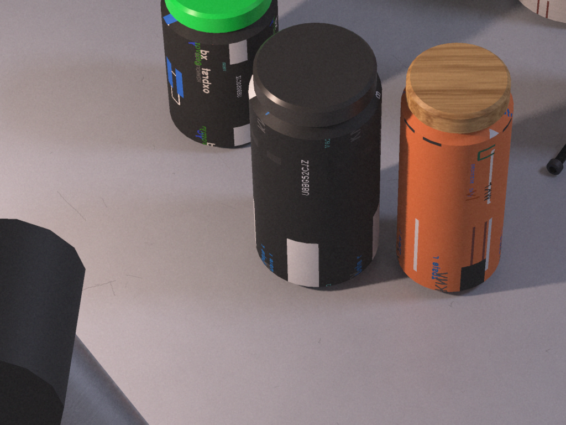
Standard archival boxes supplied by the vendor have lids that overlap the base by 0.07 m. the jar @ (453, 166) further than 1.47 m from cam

no

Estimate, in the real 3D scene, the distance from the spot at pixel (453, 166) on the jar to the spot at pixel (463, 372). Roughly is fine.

0.13 m

